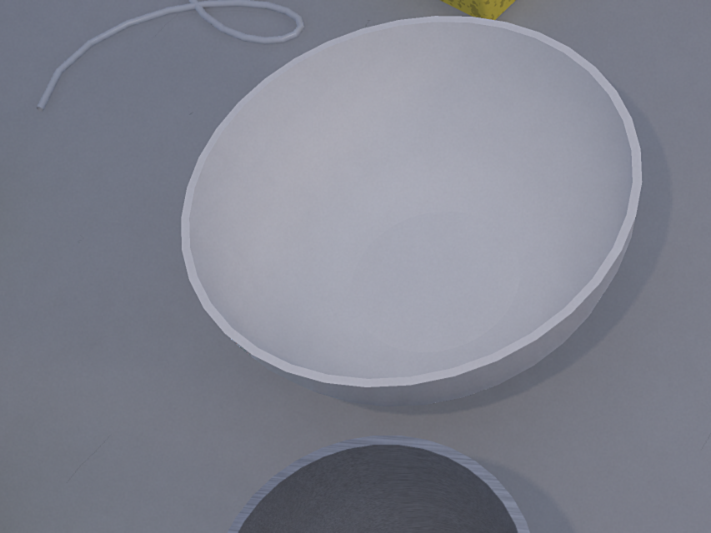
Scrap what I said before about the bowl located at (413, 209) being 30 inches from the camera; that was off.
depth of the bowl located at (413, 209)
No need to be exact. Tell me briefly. About 22 inches.
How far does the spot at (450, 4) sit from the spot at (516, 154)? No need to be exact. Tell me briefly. Somewhere around 4 inches.
